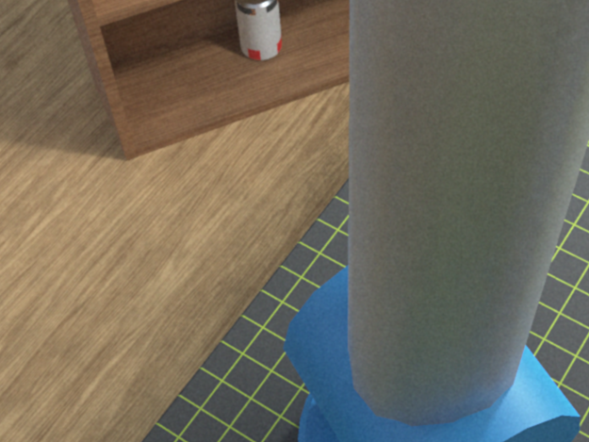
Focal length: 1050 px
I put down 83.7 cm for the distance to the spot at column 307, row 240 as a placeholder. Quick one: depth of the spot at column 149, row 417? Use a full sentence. Measured from the camera, the spot at column 149, row 417 is 136.9 cm away.
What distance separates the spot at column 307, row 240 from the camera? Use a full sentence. Along the camera's viewing axis, the spot at column 307, row 240 is 70 cm out.
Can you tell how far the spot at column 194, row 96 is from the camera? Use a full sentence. The camera depth at the spot at column 194, row 96 is 164.9 cm.
